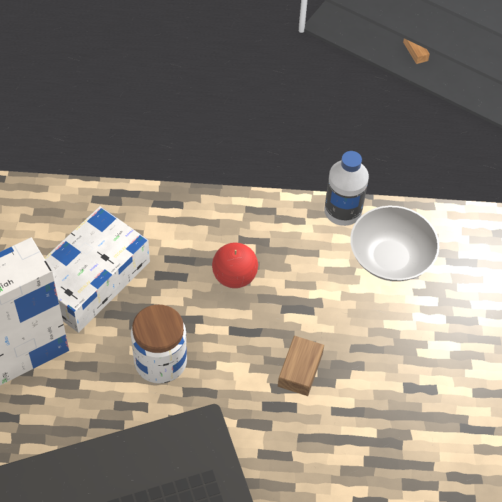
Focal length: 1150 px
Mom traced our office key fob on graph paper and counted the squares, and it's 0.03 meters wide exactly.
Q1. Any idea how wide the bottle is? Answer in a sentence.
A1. It measures about 0.06 meters.

